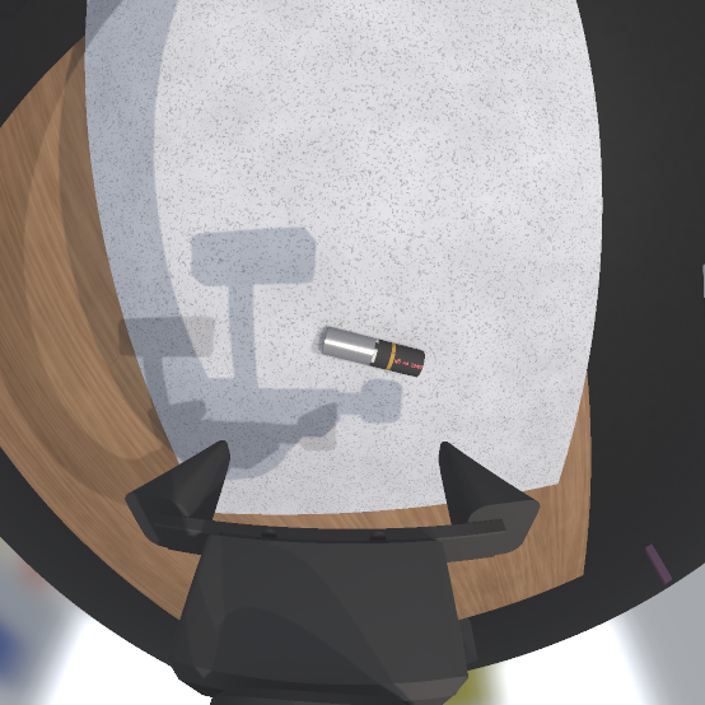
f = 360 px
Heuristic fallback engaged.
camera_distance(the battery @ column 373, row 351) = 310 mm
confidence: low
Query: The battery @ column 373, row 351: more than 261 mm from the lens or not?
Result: Nope.
